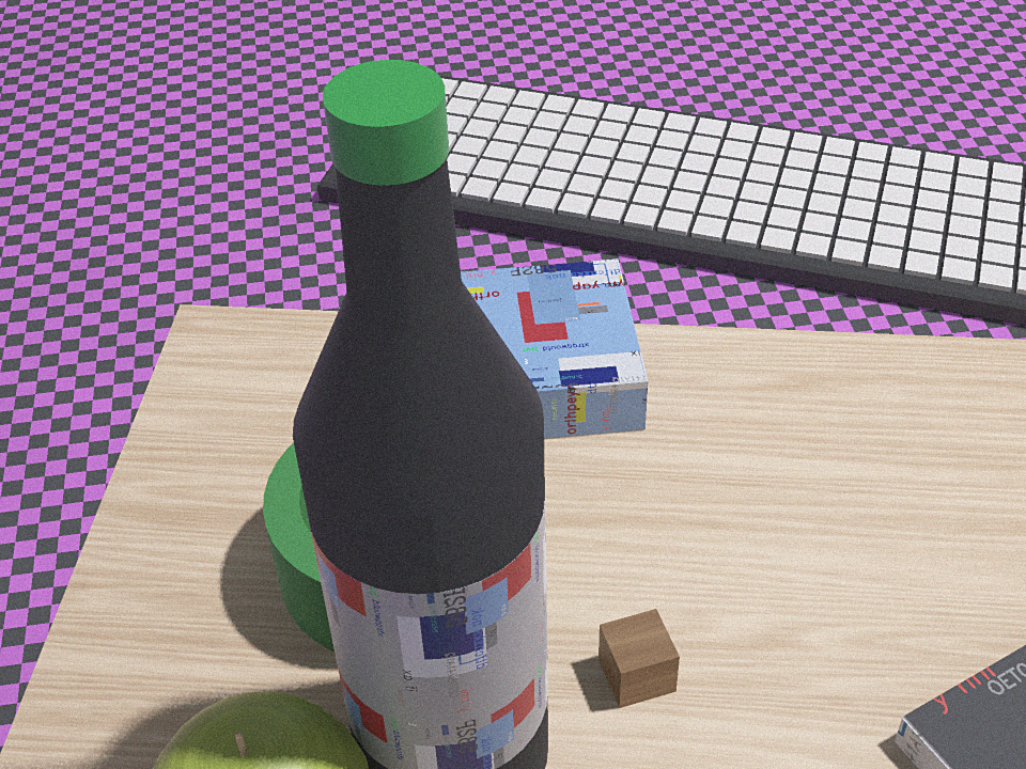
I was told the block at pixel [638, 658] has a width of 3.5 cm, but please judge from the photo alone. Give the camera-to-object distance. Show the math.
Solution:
Real span ≈ 3.2 cm
Edges: (602, 668), (675, 647)
Span in the image = √((675 - 602)² + (668 - 647)²) = 76 px
Focal length ≈ 1380 px
Depth = focal length × real span / span in the image = 1380 × 3.2 / 76 = 58.1 cm
